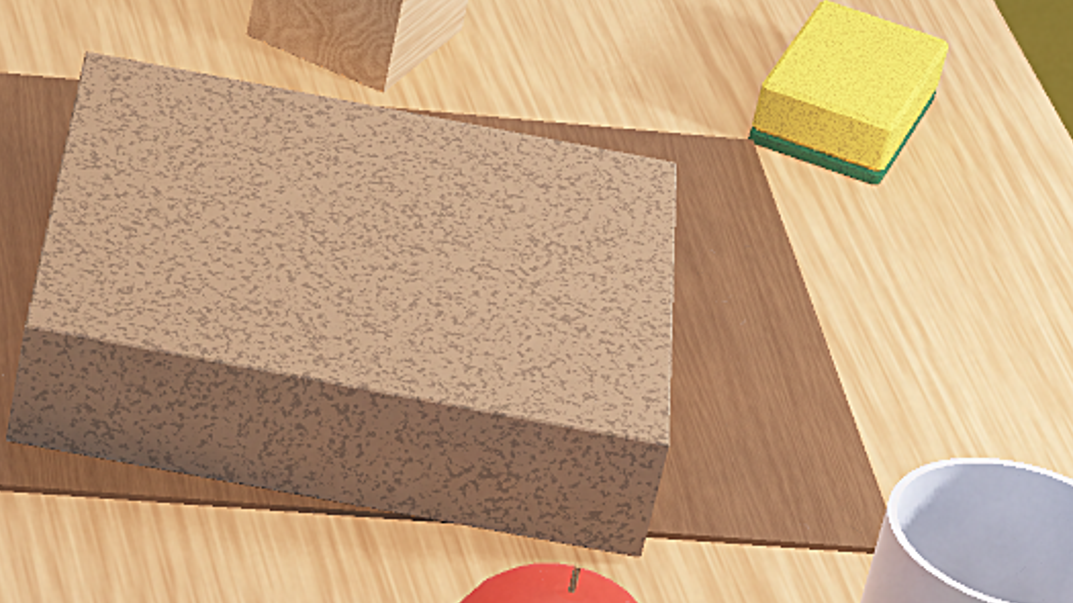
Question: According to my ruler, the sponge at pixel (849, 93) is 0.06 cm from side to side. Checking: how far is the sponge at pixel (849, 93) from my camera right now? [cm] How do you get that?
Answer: 0.06 cm can't be right, so I'll go by the picture.
True size: about 6.2 cm
Opposite edges: (775, 66), (920, 116)
Size in pixels = sqrt((920 - 775)^2 + (116 - 66)^2) = 153 px
Focal length: about 5290 px
Depth = focal length * true size / size in pixels = 5290 * 6.2 / 153 = 214.4 cm
